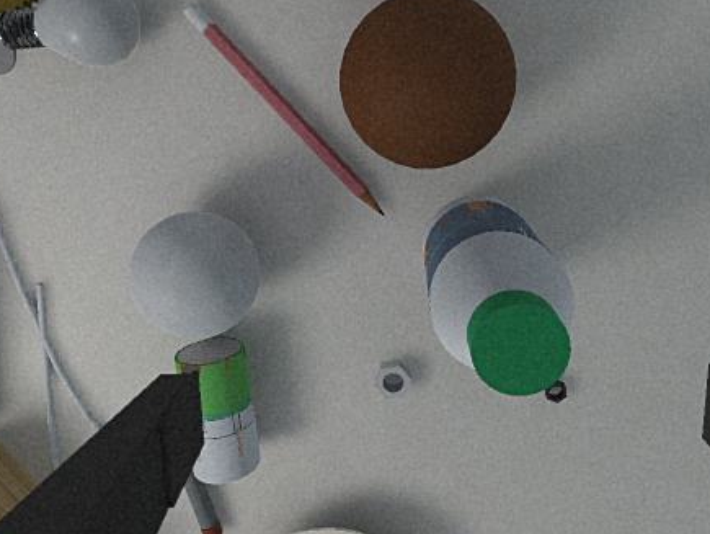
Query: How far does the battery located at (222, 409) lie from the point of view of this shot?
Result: 31.6 cm
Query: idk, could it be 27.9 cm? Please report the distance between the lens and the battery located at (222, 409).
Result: 31.6 cm
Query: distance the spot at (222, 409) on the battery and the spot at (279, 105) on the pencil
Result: 14.2 cm
